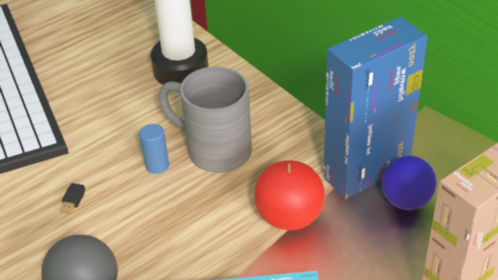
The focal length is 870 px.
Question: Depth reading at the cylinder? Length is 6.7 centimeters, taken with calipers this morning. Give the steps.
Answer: Real span ≈ 6.7 cm (given)
Endpoints: (150, 123), (158, 173)
Span in pixels = √((158 - 150)² + (173 - 123)²) = 51 px
Depth = focal length × real span / span in pixels = 870 × 6.7 / 51 = 114.3 cm
